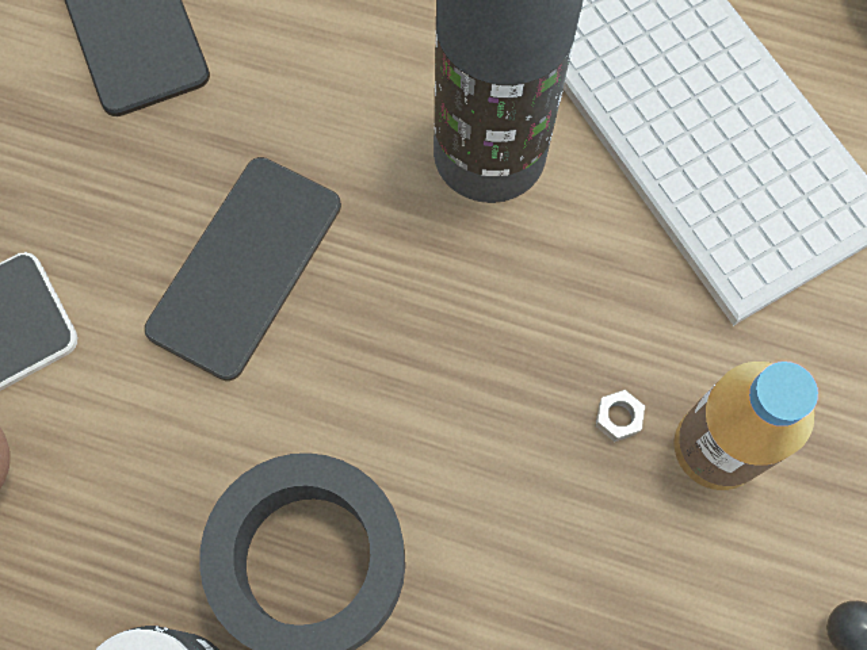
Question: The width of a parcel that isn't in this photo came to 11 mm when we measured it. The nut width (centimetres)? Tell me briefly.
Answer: The nut measures 2.7 cm across.

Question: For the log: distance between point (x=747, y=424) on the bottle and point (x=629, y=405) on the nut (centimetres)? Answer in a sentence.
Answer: Measured in 3D, the distance from point (x=747, y=424) on the bottle to point (x=629, y=405) on the nut is 11.4 cm.

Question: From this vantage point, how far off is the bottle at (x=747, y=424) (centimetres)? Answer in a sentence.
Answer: The bottle at (x=747, y=424) has a depth from the camera of 56.2 cm.

